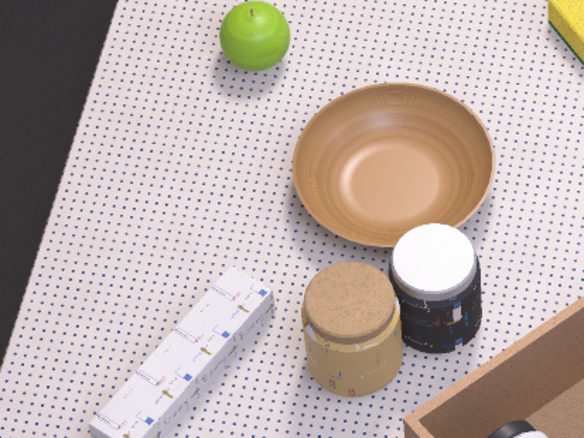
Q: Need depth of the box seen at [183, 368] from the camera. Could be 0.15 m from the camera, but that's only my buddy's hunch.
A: around 2.65 m
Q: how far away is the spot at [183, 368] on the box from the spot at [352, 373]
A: around 0.15 m
